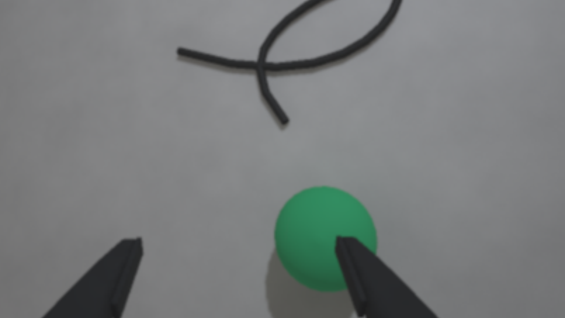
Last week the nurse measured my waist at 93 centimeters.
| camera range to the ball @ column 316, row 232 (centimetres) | 16.3 |
